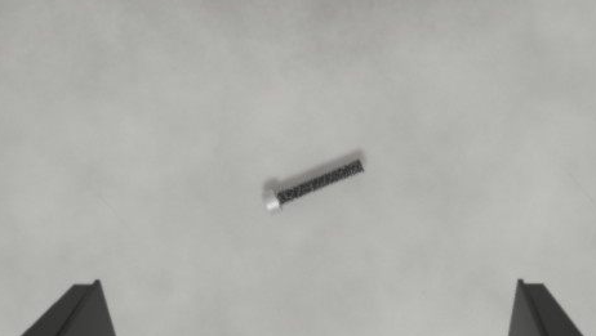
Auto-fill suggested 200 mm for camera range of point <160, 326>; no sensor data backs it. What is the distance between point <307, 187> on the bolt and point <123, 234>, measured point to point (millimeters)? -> roughly 96 mm
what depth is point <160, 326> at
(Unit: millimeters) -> roughly 294 mm
